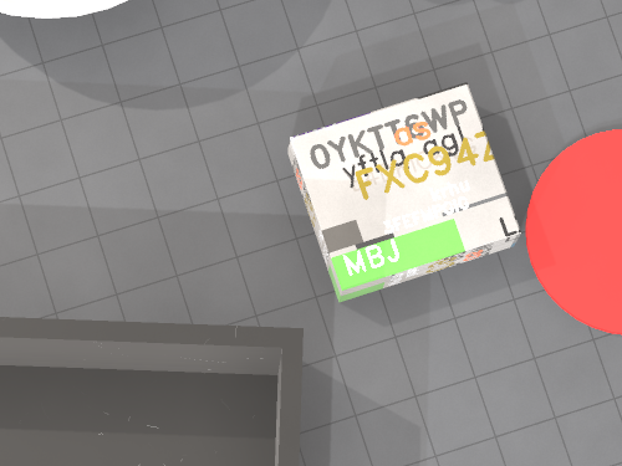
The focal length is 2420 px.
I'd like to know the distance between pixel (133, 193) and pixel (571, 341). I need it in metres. 0.21m
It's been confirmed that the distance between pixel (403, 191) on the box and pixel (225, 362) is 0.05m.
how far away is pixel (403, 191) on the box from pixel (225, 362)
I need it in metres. 0.05m
